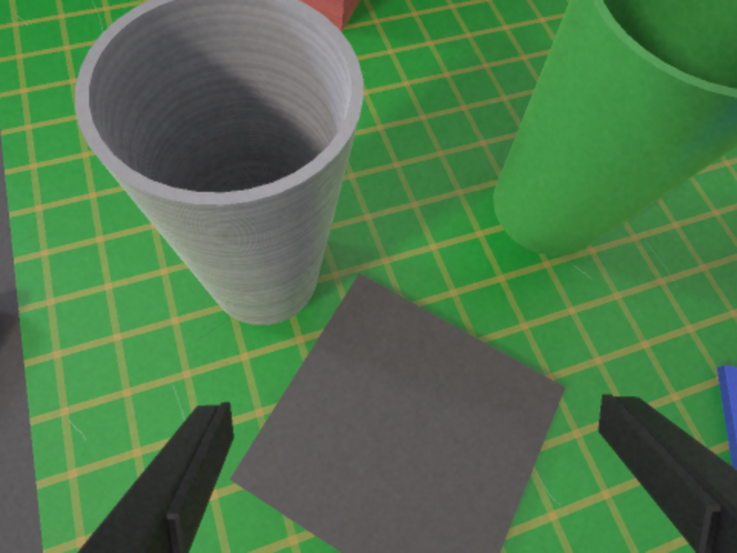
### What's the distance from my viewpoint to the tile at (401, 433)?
approx. 19.9 cm

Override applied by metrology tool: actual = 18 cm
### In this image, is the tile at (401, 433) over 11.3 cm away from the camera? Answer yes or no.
yes

